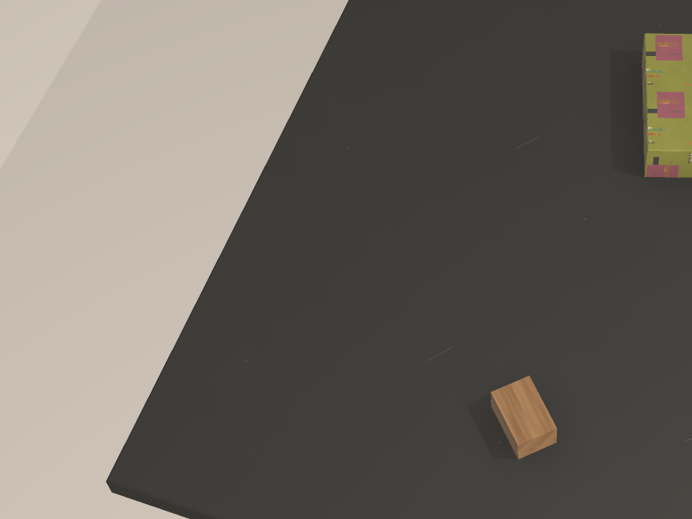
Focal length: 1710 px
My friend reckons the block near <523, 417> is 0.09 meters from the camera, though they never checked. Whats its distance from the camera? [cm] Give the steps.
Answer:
True size ≈ 4.2 cm
Endpoints: (502, 428), (544, 406)
Size in the image = sqrt((544 - 502)^2 + (428 - 406)^2) = 47 px
Depth = focal length * true size / size in the image = 1710 * 4.2 / 47 = 152.8 cm
